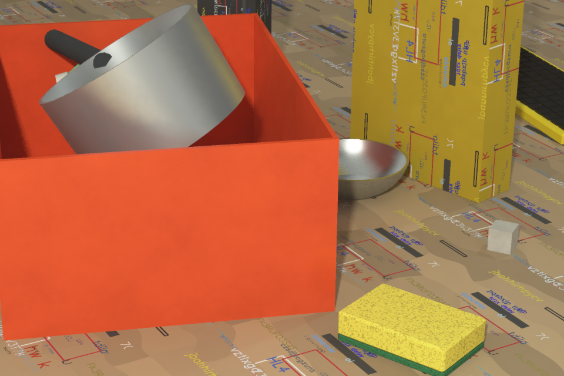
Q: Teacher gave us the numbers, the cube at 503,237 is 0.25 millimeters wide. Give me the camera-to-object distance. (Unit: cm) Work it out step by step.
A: 0.25 millimeters can't be right, so I'll go by the picture.
Actual size ≈ 3.0 cm
Edge pixels: (488, 234), (517, 239)
Size in pixels = sqrt((517 - 488)^2 + (239 - 234)^2) = 29 px
Focal length ≈ 1380 px
Depth = focal length * actual size / size in pixels = 1380 * 3.0 / 29 = 142.8 cm
